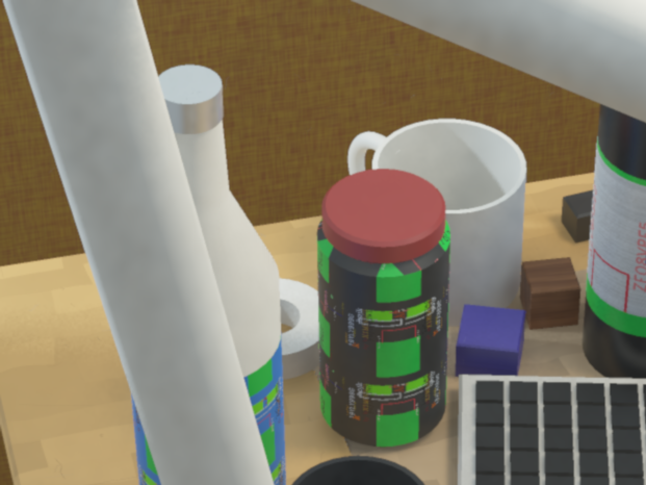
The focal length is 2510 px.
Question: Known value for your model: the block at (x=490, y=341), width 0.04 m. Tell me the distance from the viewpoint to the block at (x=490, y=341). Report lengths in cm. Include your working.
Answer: Real size ≈ 4.0 cm (from the question)
Opposite edges: (456, 339), (522, 346)
Apparent size = √((522 − 456)² + (346 − 339)²) = 66 px
Depth = focal length × real size / apparent size = 2510 × 4.0 / 66 = 152.1 cm
